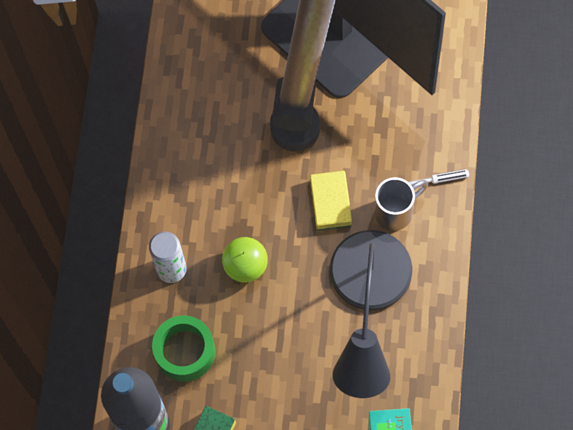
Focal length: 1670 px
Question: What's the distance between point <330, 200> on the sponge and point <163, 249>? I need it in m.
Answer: 0.33

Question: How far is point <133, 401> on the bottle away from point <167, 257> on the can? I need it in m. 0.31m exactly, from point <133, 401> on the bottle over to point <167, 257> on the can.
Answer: 0.31

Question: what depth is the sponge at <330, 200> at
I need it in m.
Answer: 2.93

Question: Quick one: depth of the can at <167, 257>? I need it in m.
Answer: 2.79

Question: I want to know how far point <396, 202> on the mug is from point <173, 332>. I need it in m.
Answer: 0.46

